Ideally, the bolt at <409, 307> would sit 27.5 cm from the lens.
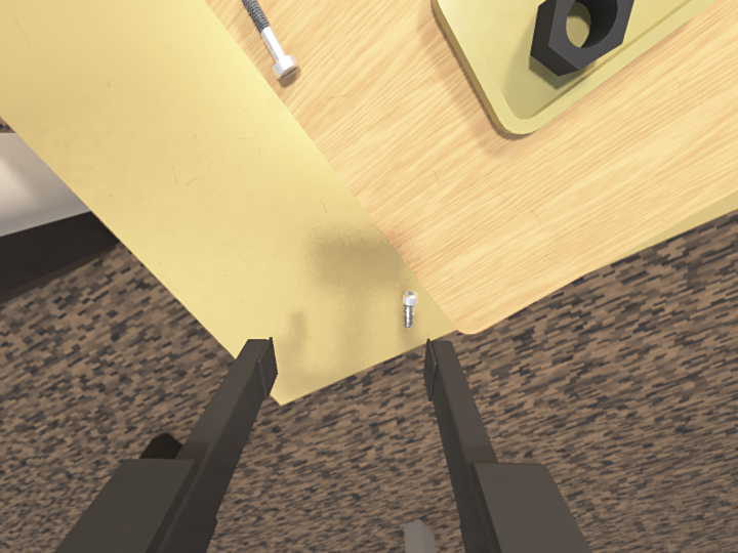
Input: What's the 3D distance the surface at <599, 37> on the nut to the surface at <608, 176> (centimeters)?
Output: Approximately 8.7 cm.
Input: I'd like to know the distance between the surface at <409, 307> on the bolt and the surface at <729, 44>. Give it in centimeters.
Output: Approximately 25 cm.
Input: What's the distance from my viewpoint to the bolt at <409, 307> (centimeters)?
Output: Approximately 24.5 cm.
